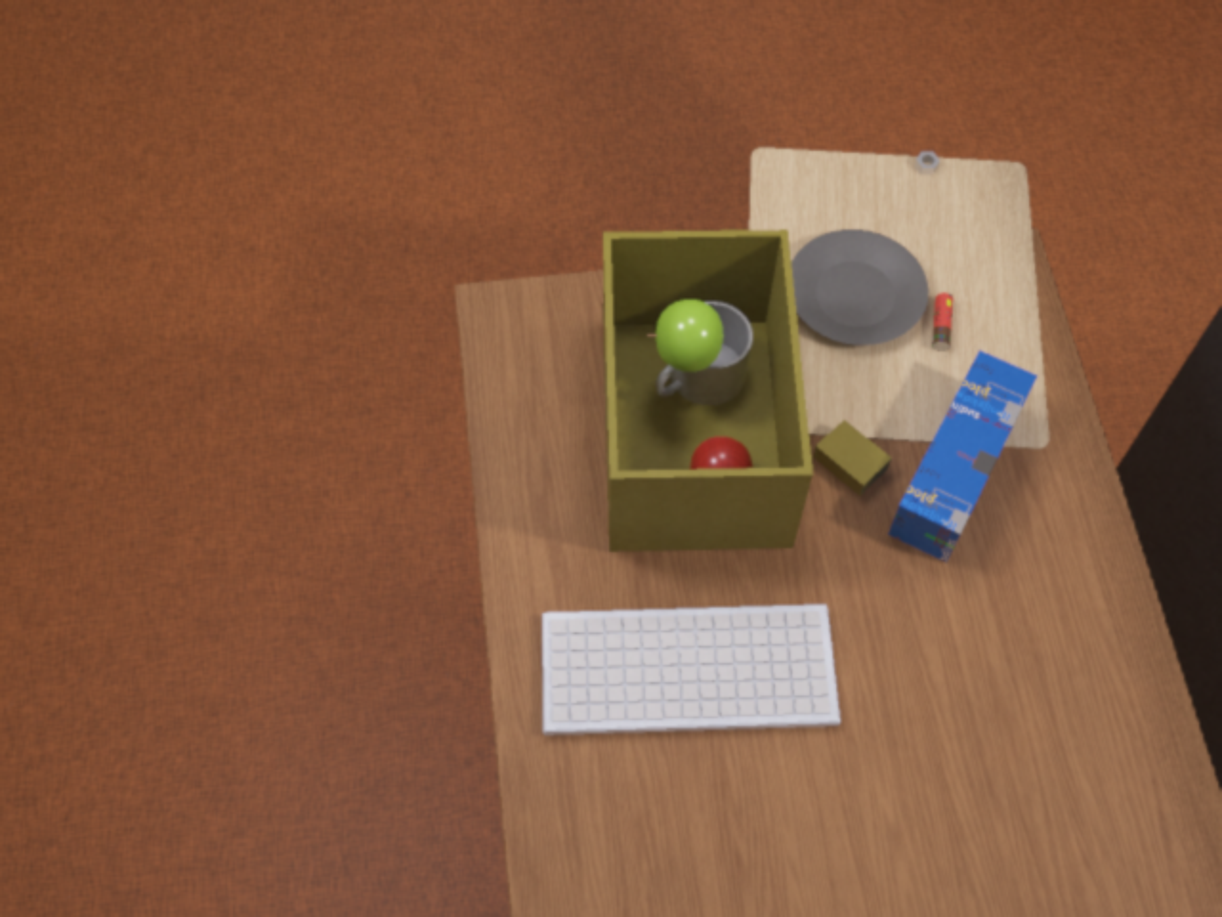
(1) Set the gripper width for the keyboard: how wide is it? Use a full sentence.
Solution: In reality, the keyboard is 13 centimeters wide.
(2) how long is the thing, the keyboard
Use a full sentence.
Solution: Along its longest axis, the keyboard measures 30 centimeters.
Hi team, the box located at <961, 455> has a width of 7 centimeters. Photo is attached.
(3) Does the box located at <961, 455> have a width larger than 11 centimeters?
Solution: no
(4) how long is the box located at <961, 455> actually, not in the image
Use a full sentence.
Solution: Along its longest axis, the box located at <961, 455> measures 23 centimeters.
